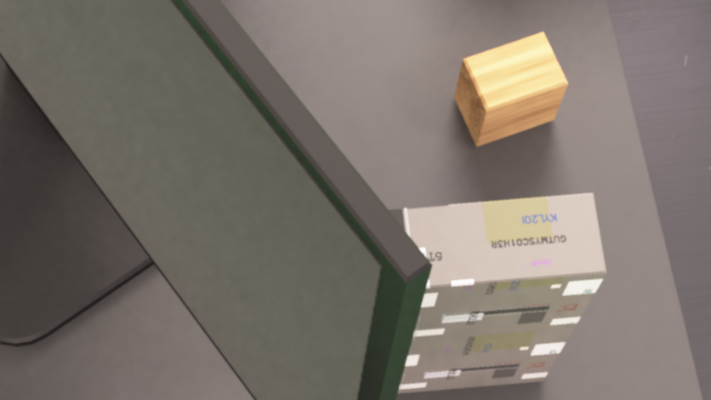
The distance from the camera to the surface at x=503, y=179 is 89.4 centimetres.
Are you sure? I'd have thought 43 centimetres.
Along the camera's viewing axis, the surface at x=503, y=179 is 89.4 centimetres out.
